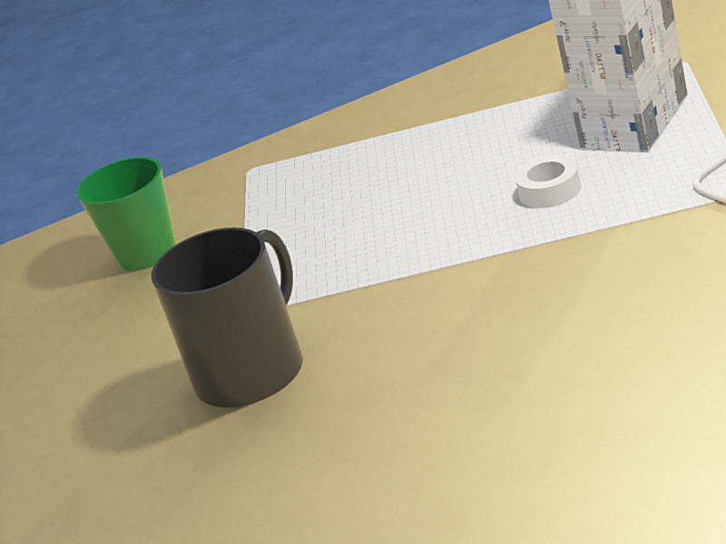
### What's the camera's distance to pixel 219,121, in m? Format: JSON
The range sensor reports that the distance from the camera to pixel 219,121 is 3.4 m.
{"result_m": 3.4}

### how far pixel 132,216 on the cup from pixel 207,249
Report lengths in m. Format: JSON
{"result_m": 0.18}

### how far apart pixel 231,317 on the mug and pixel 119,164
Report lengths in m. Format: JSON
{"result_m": 0.33}

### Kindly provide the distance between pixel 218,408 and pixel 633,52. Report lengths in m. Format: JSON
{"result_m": 0.46}

